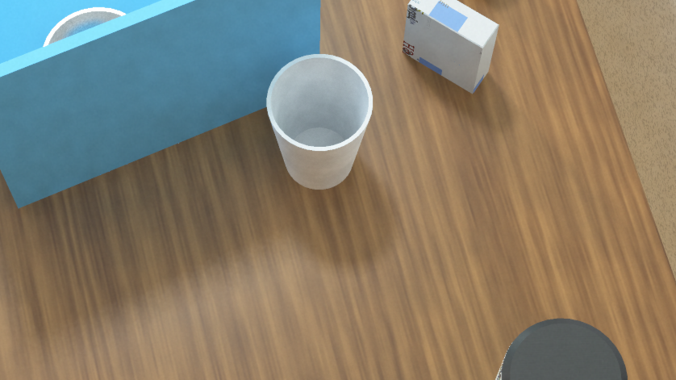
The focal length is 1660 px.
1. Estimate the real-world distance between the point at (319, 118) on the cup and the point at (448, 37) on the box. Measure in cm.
12.1 cm
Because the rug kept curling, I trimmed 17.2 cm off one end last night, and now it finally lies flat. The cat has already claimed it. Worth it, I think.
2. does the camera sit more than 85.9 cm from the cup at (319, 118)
Yep
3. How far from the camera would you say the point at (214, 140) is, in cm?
132.8 cm
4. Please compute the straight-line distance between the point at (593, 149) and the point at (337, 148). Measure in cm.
23.6 cm
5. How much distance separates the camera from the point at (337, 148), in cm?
121.2 cm
